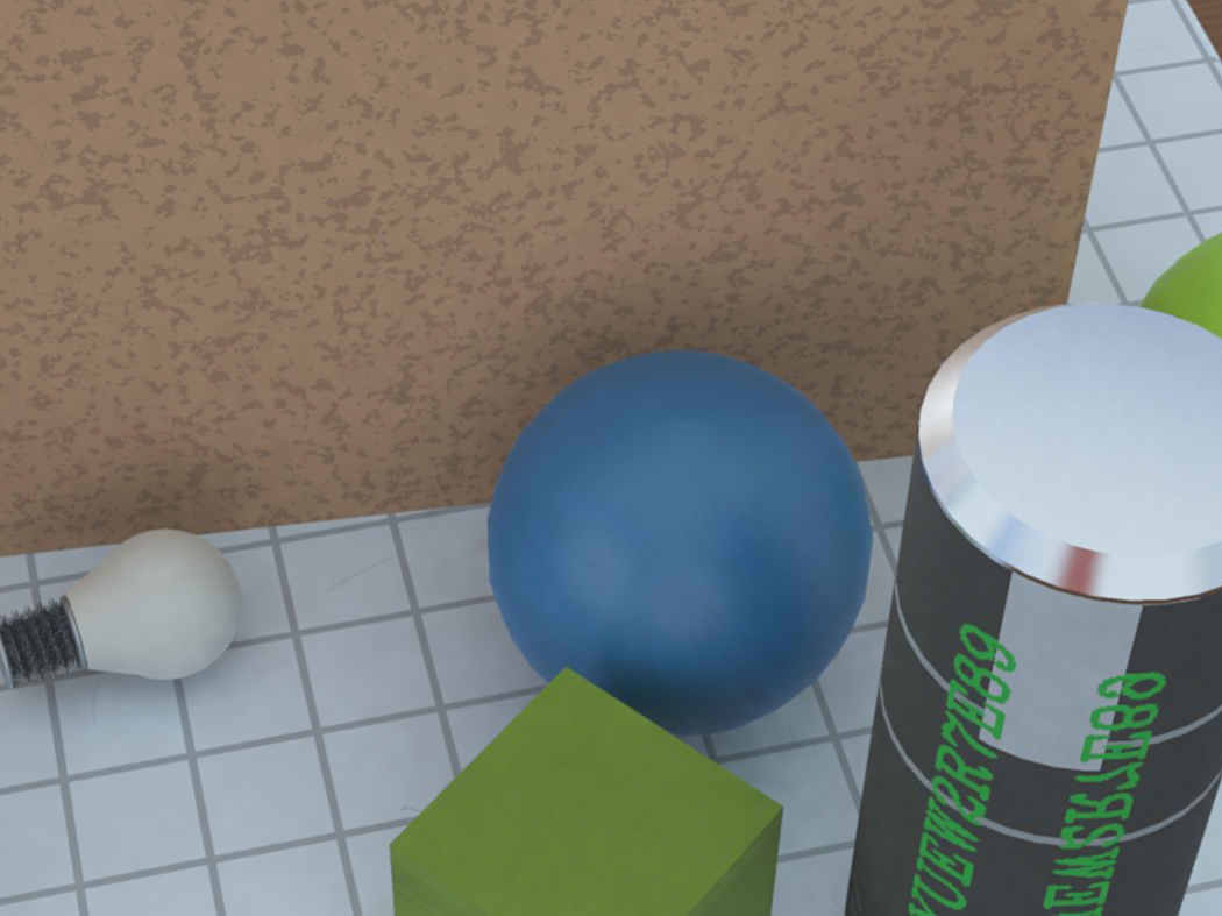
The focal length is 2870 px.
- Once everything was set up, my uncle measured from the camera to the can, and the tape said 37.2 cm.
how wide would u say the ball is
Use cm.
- 6.5 cm wide.
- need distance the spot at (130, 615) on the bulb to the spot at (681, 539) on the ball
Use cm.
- It comes to 10.2 cm.
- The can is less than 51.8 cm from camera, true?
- yes
